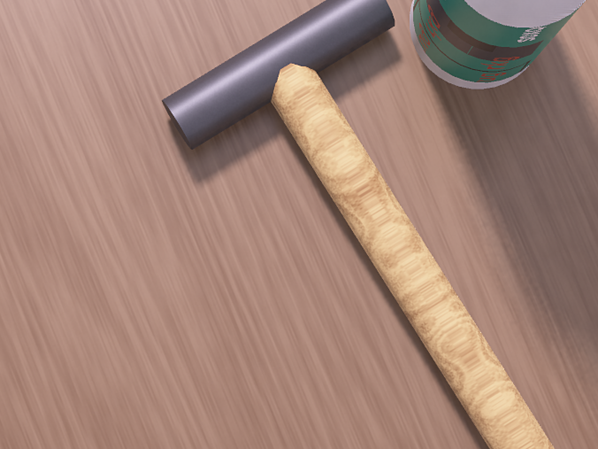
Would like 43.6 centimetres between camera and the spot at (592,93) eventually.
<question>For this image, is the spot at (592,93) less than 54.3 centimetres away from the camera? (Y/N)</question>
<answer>N</answer>
